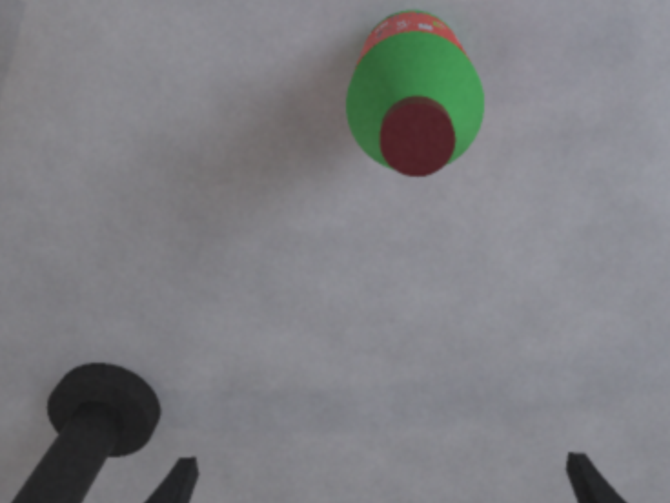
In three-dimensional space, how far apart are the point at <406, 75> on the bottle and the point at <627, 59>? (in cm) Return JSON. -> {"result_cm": 20.4}
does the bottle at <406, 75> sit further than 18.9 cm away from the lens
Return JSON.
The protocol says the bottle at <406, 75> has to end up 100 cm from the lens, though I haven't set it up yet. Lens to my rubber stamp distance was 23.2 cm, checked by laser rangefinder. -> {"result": true}
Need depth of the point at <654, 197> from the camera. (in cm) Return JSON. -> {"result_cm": 40.7}
